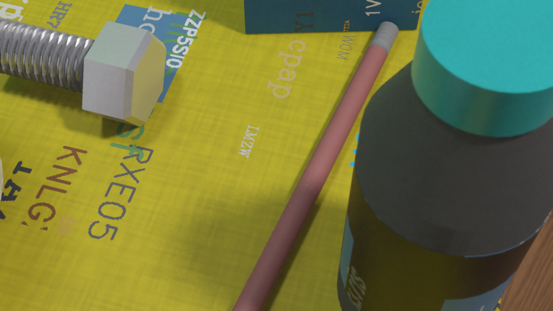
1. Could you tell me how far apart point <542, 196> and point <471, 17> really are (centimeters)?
4.1
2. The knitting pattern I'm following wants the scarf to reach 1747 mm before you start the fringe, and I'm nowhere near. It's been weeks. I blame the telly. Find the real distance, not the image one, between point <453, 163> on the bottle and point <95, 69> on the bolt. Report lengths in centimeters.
13.8
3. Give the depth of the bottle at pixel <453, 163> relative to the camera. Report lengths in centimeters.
14.8
